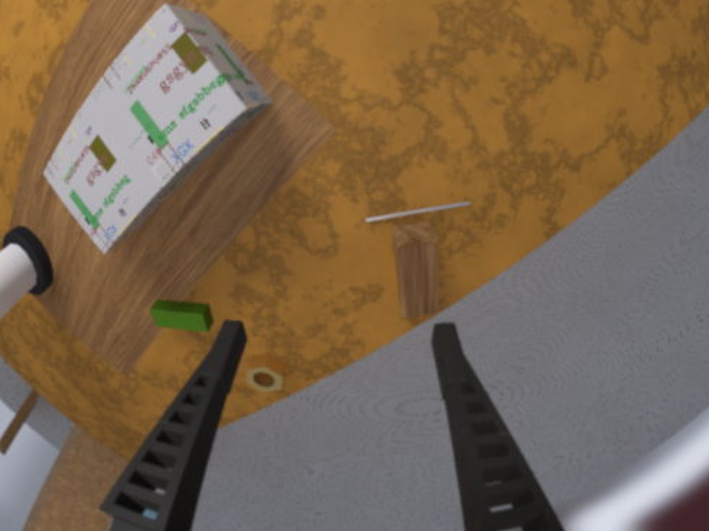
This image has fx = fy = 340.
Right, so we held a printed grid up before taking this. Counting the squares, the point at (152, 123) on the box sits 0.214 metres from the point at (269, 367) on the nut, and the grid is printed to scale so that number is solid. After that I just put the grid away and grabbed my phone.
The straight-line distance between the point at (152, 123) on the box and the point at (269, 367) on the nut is 0.214 metres.
